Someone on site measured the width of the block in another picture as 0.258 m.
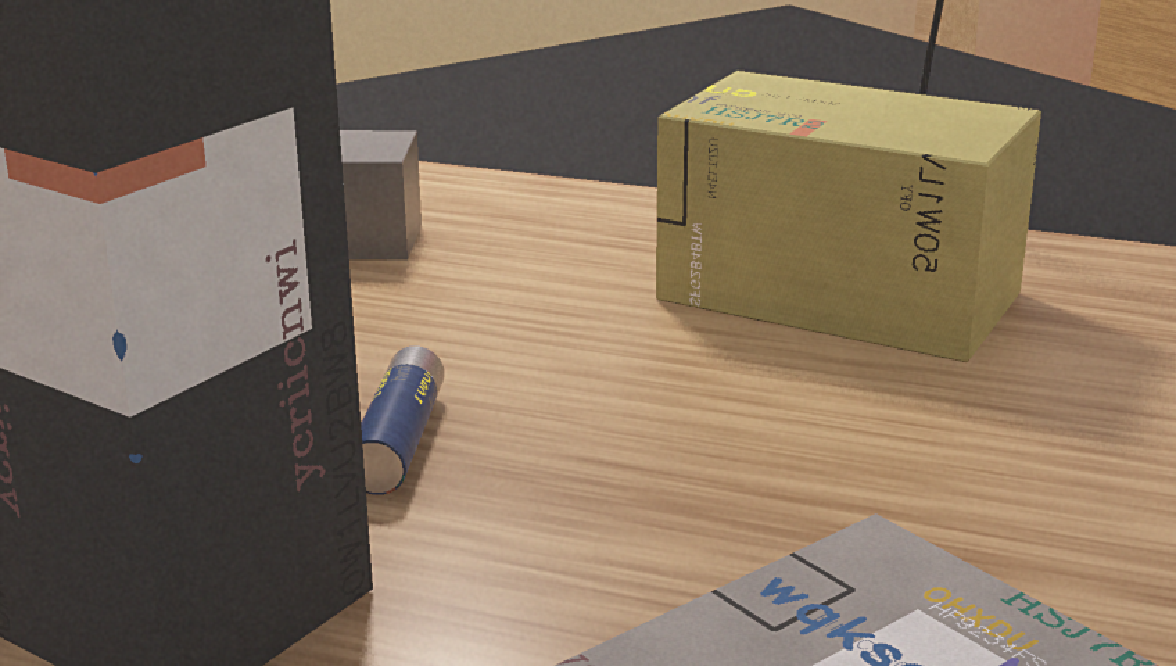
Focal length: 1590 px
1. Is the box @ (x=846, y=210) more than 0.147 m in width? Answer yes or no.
No
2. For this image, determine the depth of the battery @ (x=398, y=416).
0.472 m
